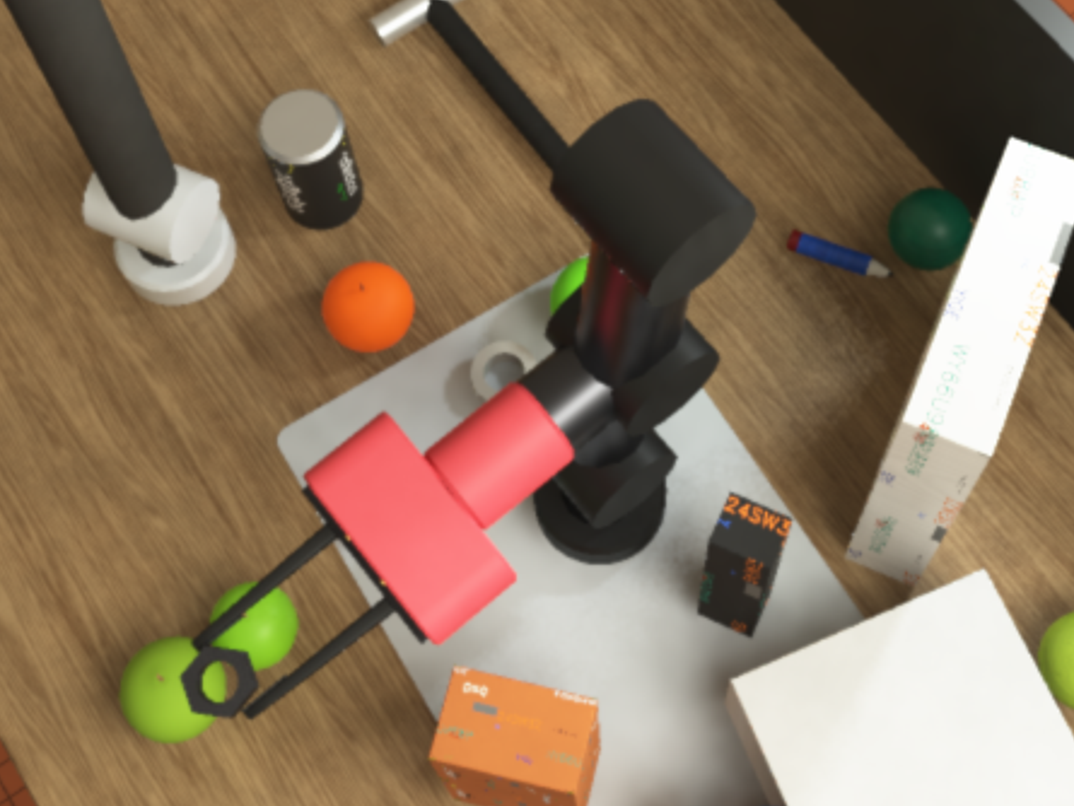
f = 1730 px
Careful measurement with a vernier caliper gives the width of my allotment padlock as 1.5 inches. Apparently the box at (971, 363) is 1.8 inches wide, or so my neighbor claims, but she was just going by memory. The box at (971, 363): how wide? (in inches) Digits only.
2.3
